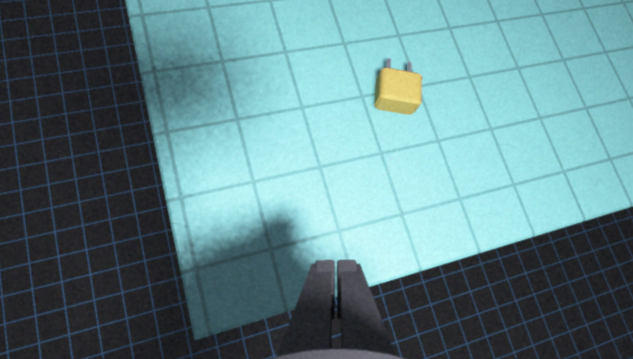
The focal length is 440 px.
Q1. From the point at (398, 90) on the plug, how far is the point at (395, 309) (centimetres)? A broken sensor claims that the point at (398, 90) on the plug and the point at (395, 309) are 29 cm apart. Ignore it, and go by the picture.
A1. 78.4cm.

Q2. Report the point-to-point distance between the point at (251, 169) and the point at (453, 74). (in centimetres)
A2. 20.5cm.

